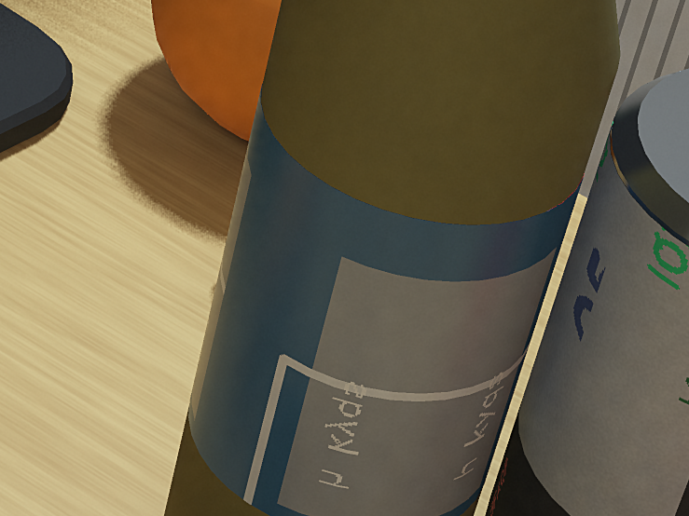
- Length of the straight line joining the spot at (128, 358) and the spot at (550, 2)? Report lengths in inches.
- Around 7.2 inches, point to point.
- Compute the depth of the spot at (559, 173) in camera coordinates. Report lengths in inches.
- Estimated at 18.2 inches.
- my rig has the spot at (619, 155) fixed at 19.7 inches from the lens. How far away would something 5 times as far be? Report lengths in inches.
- That would be 98.5 inches.
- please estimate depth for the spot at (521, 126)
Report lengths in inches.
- 17.6 inches from the camera.
